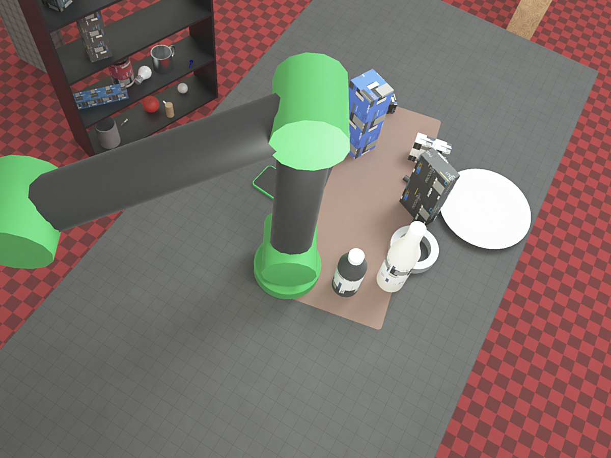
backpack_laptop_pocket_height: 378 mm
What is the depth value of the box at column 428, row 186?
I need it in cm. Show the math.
Real size ≈ 9.5 cm
Edges: (410, 175), (447, 197)
Size in pixels = √((447 - 410)² + (197 - 175)²) = 43 px
Focal length ≈ 570 px
Depth = focal length · real size / size in pixels = 570 · 9.5 / 43 = 125.9 cm
